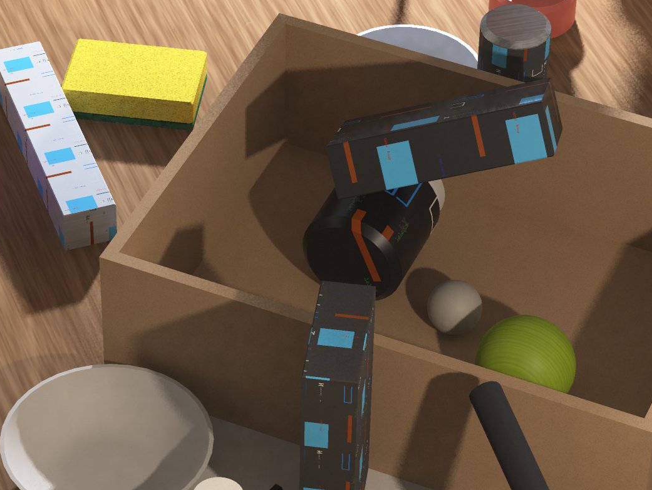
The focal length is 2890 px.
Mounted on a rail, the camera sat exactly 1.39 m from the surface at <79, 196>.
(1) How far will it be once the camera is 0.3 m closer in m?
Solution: 1.09
